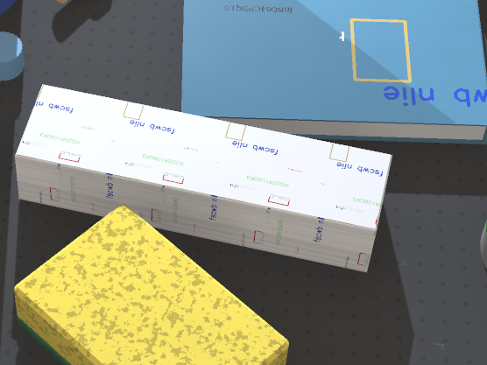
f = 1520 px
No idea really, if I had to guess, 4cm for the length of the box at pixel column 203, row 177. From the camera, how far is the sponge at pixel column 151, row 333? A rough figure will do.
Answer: Somewhere near 67cm.
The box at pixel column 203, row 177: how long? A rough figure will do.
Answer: It's 17cm long.
